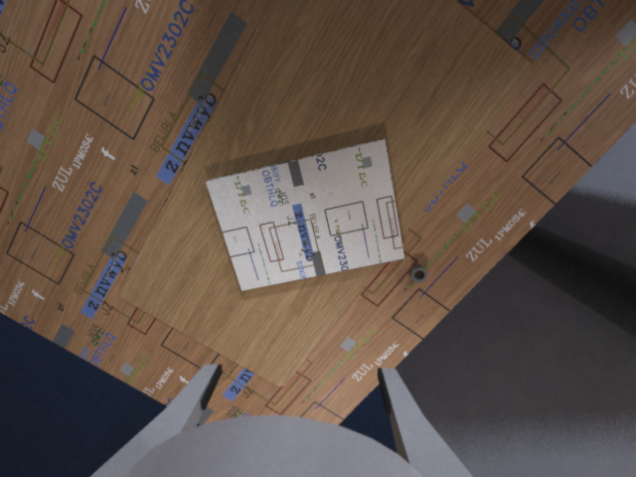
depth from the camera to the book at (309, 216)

About 374 mm

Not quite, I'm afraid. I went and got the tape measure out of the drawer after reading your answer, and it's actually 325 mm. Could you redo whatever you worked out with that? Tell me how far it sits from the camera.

325 mm

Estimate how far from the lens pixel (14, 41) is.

About 296 mm

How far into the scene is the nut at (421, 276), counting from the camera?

About 346 mm

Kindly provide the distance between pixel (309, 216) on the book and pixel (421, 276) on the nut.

About 139 mm

